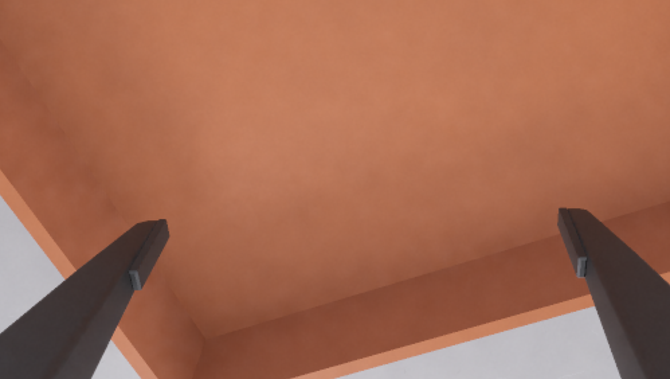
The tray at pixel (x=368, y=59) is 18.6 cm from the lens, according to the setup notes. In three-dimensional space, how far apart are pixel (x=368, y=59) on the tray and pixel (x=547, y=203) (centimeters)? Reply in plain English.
6.9 cm
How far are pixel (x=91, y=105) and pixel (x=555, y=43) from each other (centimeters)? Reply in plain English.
12.7 cm
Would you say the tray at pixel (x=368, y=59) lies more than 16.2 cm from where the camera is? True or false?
True.
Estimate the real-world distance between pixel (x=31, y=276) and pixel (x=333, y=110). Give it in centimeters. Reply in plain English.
Straight line: 11.6 cm.
